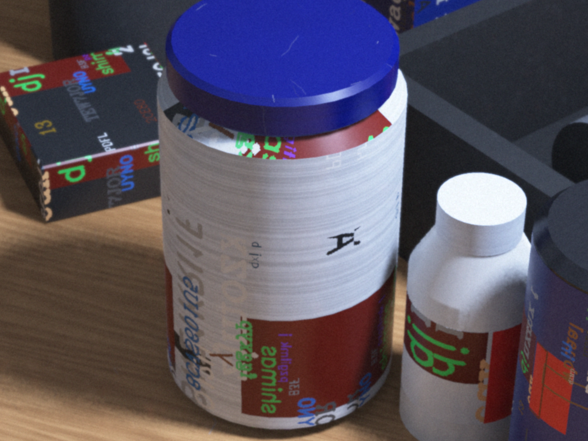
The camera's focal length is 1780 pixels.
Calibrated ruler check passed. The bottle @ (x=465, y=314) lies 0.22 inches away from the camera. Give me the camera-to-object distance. That 0.22 inches doesn't fit this picture. I'd estimate 23.8 inches.
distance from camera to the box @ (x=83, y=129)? Maybe 29.8 inches.
